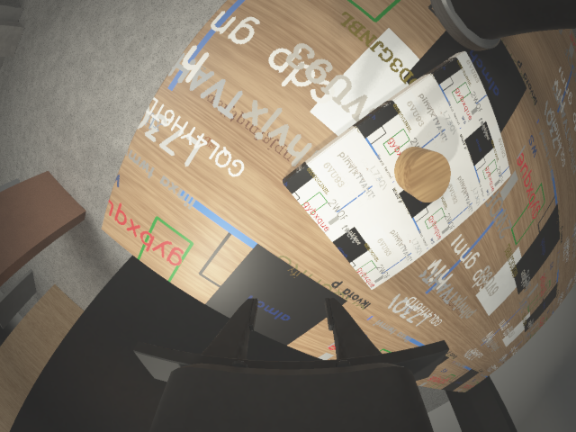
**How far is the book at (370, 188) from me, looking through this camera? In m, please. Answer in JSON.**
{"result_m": 0.181}

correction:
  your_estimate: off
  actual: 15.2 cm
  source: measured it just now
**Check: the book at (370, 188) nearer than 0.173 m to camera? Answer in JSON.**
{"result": true}

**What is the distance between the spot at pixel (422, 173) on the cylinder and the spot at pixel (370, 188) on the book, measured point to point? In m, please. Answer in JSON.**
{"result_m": 0.039}

